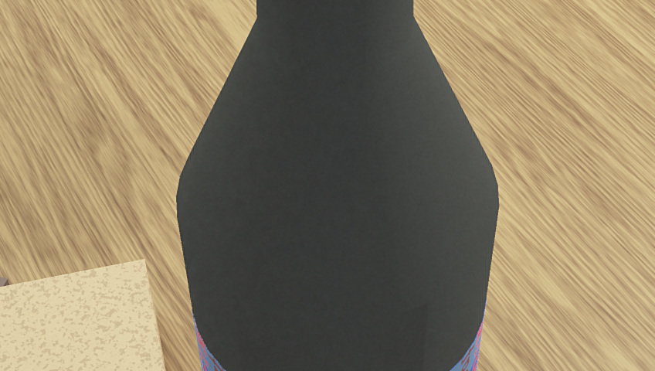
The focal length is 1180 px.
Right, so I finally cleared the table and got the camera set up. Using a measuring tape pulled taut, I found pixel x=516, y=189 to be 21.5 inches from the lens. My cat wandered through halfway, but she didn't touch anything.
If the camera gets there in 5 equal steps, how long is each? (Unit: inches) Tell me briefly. Going by the figure you gave, it's 4.3 inches.
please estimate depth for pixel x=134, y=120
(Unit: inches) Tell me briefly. It's 22.9 inches away.
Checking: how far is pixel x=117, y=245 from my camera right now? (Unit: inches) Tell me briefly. 20.7 inches.
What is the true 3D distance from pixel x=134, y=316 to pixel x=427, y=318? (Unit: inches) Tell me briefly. 8.3 inches
